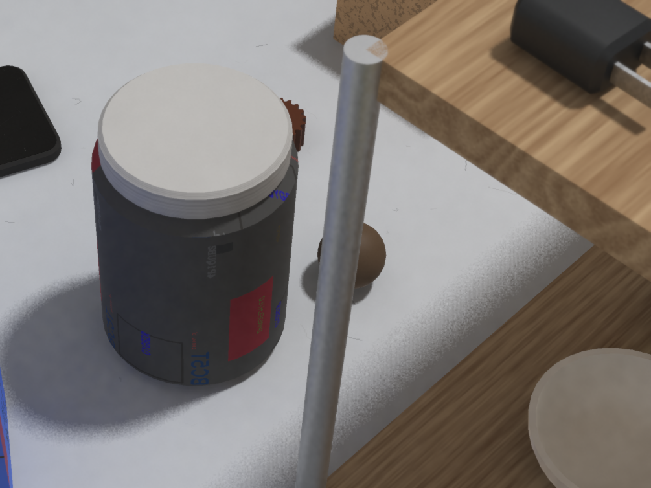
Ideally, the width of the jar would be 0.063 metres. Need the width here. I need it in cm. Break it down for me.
Depth ≈ 58.2 cm
Edge pixels: (95, 224), (293, 224)
Size in the image = 293 - 95 = 198 px
Focal length ≈ 1400 px
Physical size = depth * size in the image / focal length = 58.2 * 198 / 1400 = 8.2 cm
